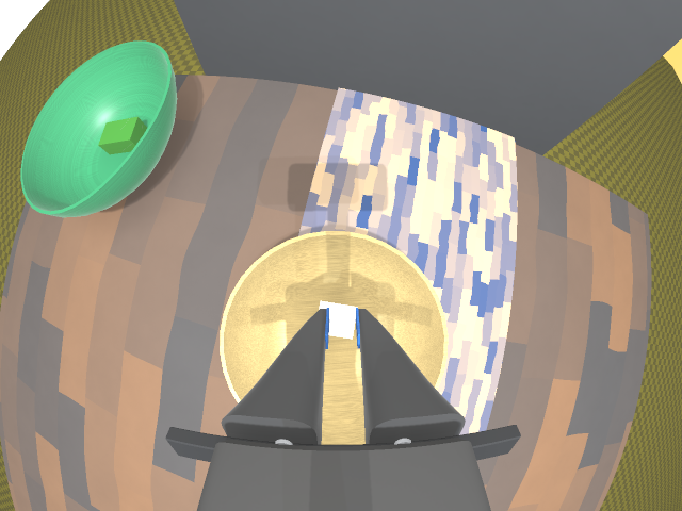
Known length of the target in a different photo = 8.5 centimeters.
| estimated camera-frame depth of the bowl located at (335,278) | 24.2 centimeters |
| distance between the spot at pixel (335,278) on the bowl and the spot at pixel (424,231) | 9.1 centimeters |
